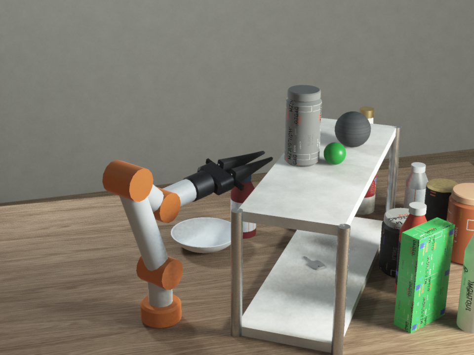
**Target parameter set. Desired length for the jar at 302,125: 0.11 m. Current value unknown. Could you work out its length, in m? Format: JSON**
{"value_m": 0.14}

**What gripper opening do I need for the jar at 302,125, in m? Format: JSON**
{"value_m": 0.06}

